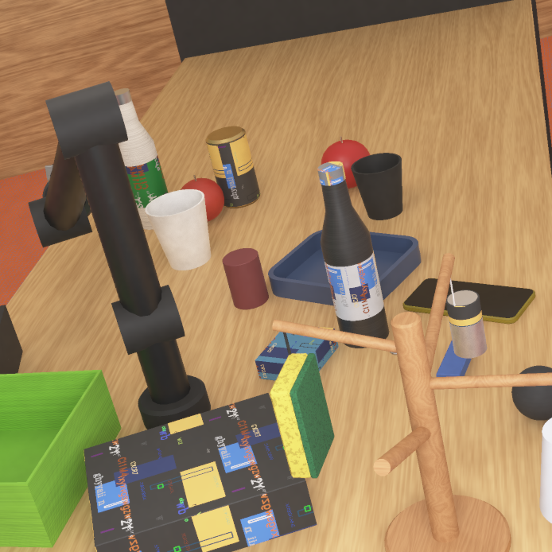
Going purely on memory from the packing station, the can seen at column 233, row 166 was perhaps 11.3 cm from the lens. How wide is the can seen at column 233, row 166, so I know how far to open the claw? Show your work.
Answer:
Depth ≈ 180.3 cm
Endpoints: (214, 172), (252, 162)
Size in the image = √((252 − 214)² + (172 − 162)²) = 39 px
Focal length ≈ 1110 px
Actual size = depth × size in the image / focal length = 180.3 × 39 / 1110 = 6.3 cm
